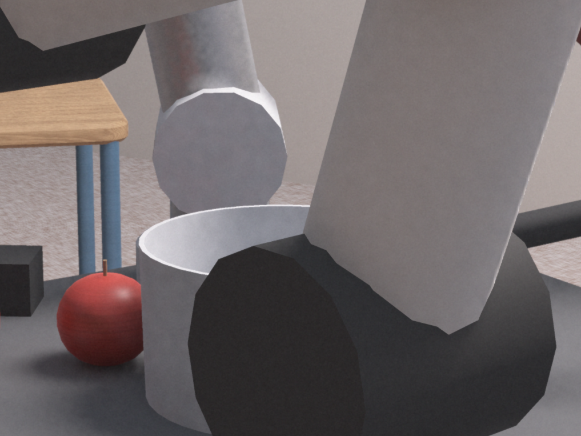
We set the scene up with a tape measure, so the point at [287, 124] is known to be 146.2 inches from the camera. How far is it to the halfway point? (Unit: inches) 73.1 inches
